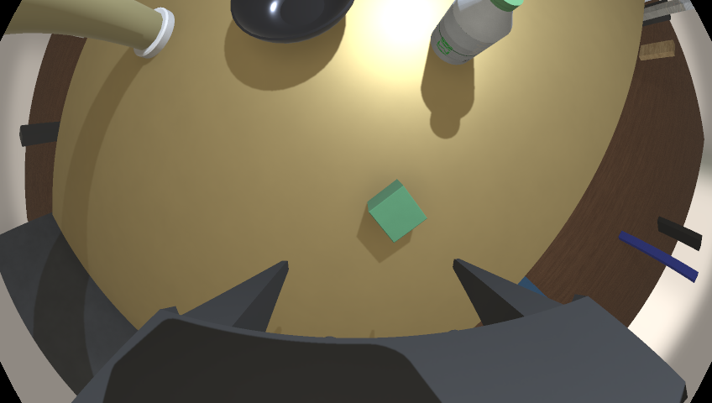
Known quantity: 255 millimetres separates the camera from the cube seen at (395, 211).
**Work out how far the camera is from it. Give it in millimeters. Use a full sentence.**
Along the camera's viewing axis, the cube seen at (395, 211) is 255 millimetres out.

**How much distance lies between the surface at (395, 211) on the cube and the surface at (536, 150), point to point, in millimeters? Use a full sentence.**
In the real scene, the surface at (395, 211) on the cube and the surface at (536, 150) are separated by 235 millimetres, point to point.

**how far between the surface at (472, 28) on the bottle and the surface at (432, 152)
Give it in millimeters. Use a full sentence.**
The distance from the surface at (472, 28) on the bottle to the surface at (432, 152) is 156 millimetres.

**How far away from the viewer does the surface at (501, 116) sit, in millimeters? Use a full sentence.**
The camera is separated from the surface at (501, 116) by 269 millimetres.

